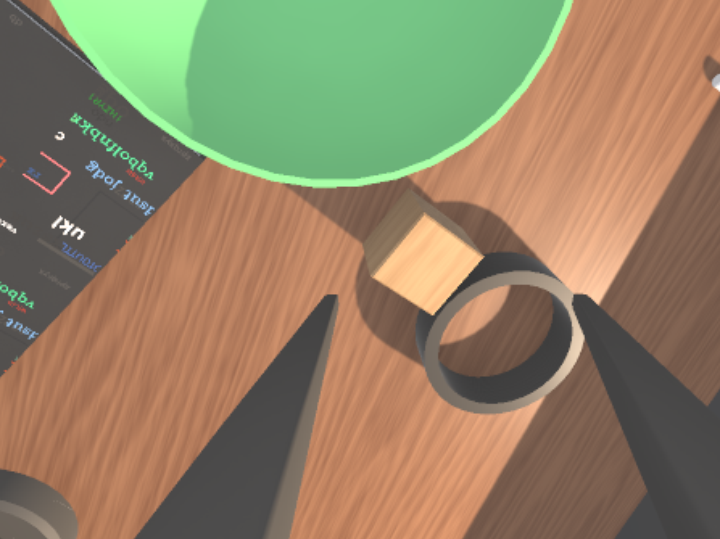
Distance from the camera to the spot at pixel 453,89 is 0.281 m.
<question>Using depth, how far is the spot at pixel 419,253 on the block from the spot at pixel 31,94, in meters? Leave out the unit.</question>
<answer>0.229</answer>
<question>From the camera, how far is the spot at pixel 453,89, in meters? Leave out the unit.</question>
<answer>0.281</answer>
